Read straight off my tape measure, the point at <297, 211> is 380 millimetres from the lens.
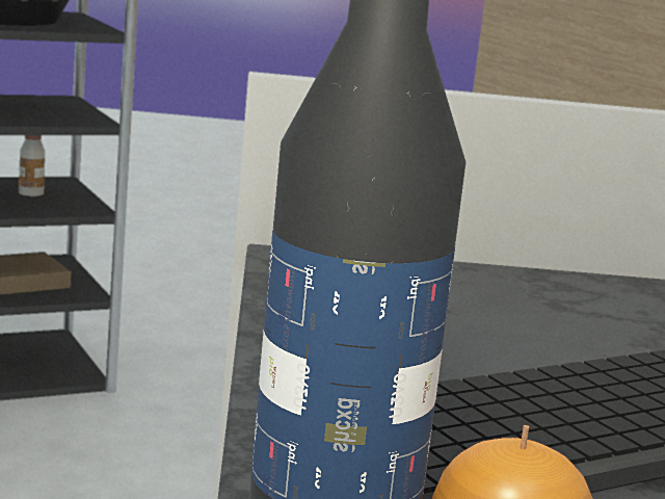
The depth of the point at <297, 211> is 380 millimetres.
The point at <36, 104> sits 1755 millimetres from the camera.
